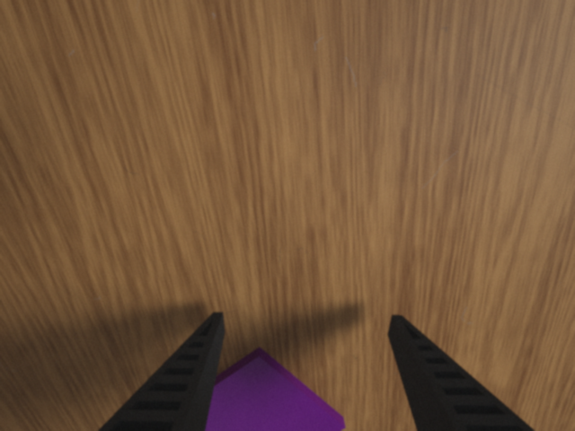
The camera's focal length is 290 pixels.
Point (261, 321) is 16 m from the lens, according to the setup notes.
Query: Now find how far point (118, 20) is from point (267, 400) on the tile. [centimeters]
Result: around 19 cm
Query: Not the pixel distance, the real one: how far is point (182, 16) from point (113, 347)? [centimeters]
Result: around 16 cm
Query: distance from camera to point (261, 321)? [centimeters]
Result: I think there's been a mix-up: it looks like 16 cm, not 16 m.
